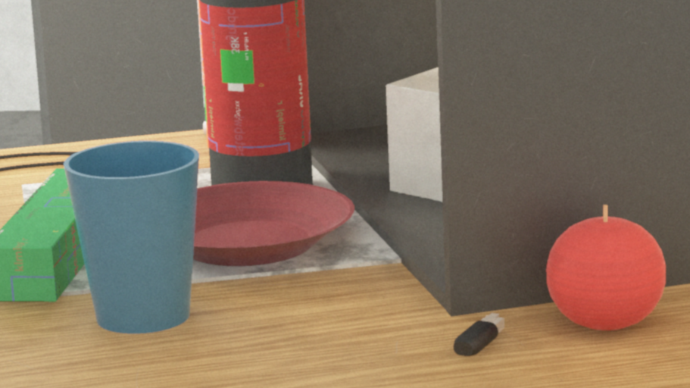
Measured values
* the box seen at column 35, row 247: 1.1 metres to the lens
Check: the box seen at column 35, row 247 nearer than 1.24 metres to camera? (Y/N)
Y

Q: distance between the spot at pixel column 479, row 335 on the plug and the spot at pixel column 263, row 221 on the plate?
about 0.22 metres

